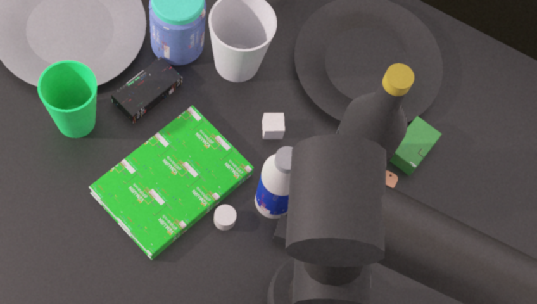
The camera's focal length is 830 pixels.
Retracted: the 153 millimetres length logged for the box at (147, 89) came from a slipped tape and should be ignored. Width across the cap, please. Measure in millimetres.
28

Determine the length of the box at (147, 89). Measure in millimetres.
94

